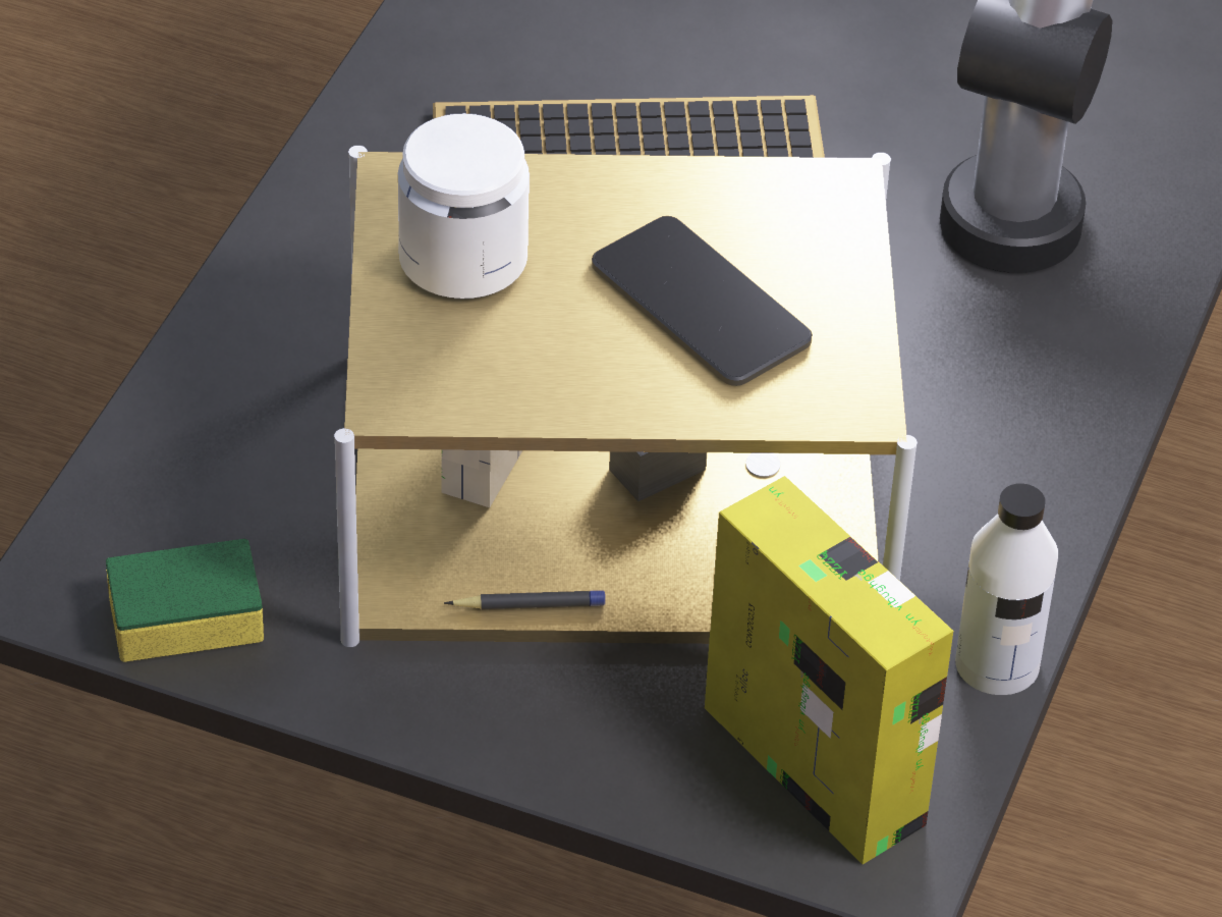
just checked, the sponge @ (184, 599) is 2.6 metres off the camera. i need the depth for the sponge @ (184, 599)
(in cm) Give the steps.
Distance ≈ 260.0 cm (given)
Answer: 260.0 cm
